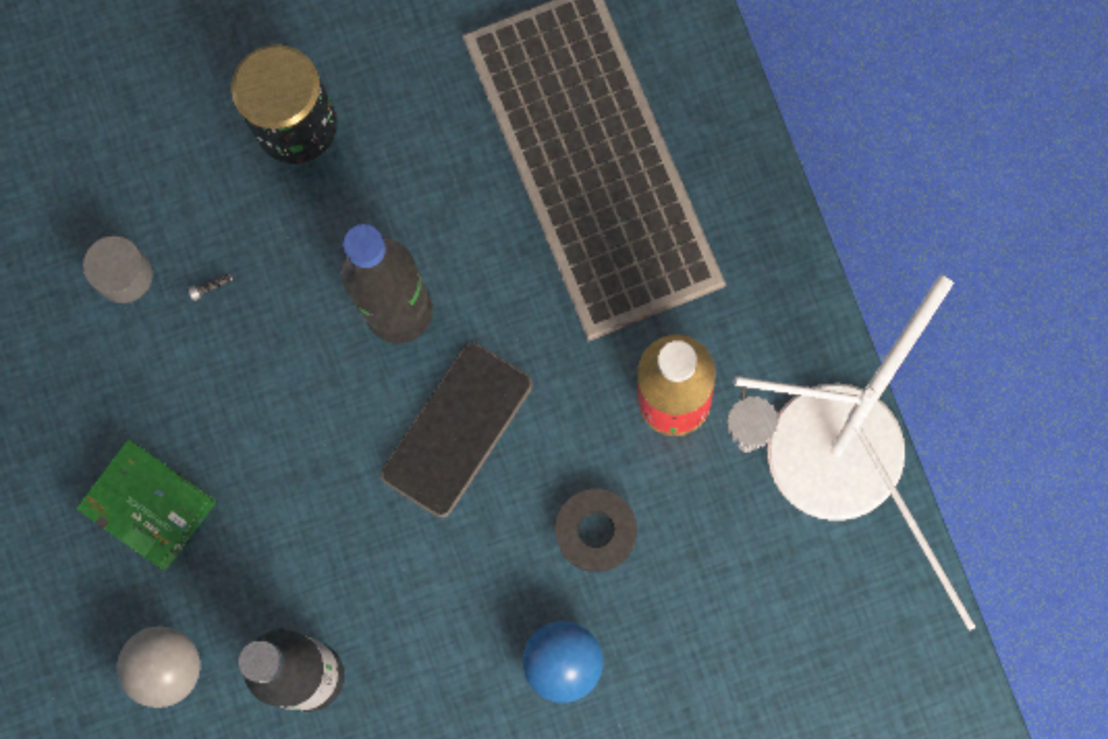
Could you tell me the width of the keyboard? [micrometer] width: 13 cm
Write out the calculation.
Actual size ≈ 13.0 cm, as given
There's nothing to calculate: the width is 13.0 cm.
